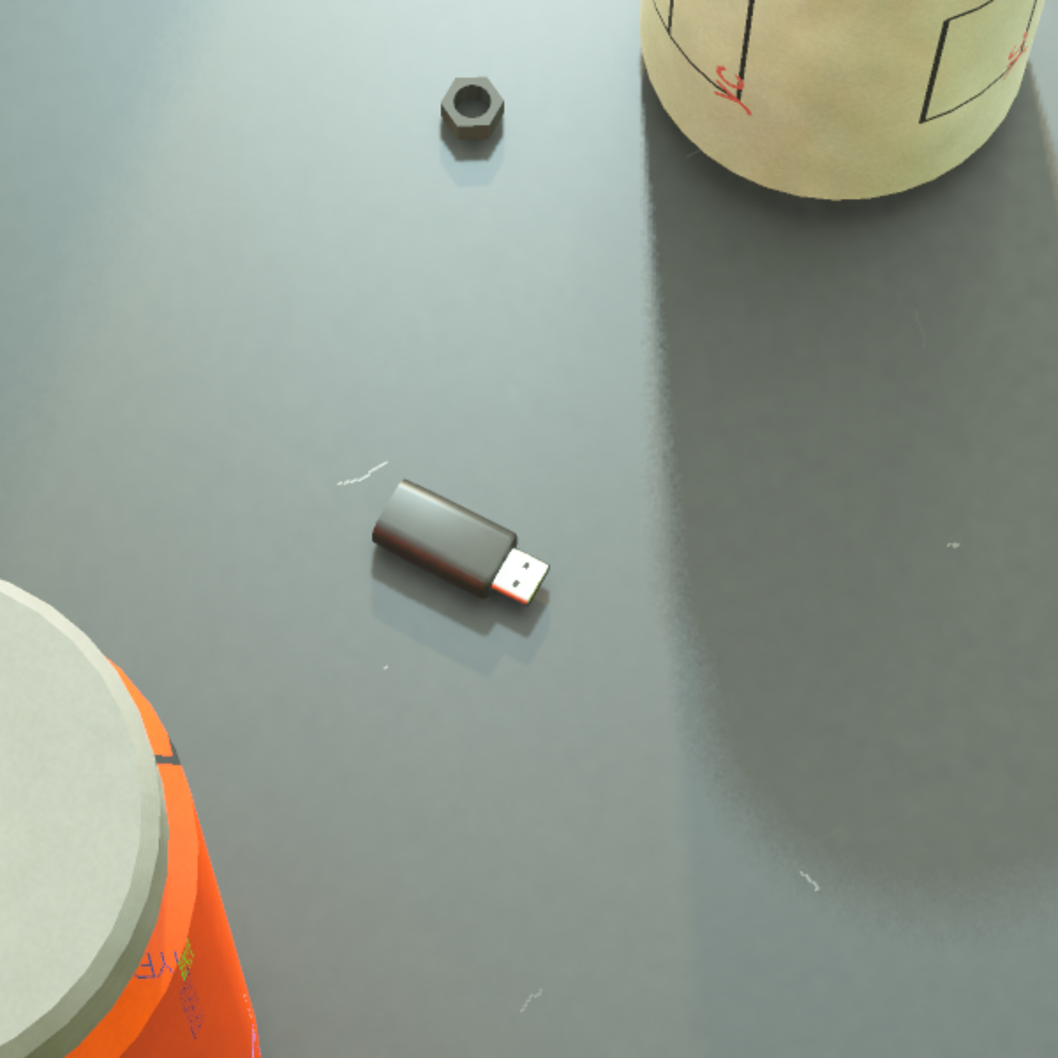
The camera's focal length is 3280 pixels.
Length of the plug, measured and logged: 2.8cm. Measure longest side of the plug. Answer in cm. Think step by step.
True span: about 2.8 cm (your figure)
There's nothing to calculate: the length is 2.8 cm.
